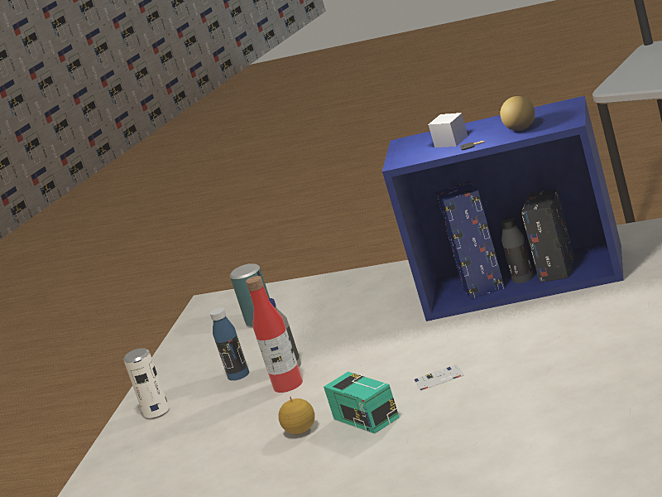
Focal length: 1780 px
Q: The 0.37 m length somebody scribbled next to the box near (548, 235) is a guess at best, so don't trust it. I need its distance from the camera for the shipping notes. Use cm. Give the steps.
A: Actual size ≈ 17.7 cm
Endpoints: (536, 192), (559, 278)
Size in pixels = √((559 - 536)² + (278 - 192)²) = 89 px
Depth = focal length × actual size / size in pixels = 1780 × 17.7 / 89 = 354.0 cm
